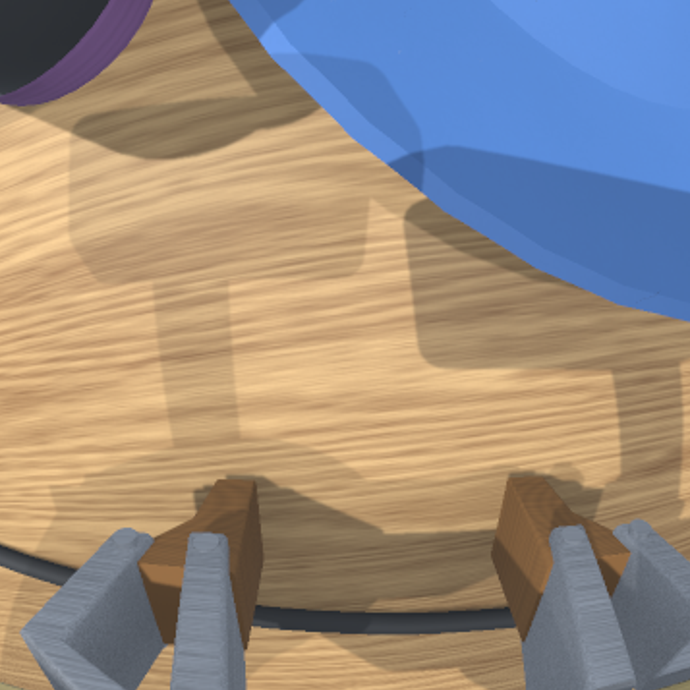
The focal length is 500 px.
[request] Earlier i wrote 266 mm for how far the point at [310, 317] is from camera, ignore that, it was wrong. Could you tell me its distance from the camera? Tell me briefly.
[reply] Seen from the camera, the point at [310, 317] lies at a depth of 94 mm.
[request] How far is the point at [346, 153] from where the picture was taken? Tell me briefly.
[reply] Measured from the camera, the point at [346, 153] is 84 mm away.
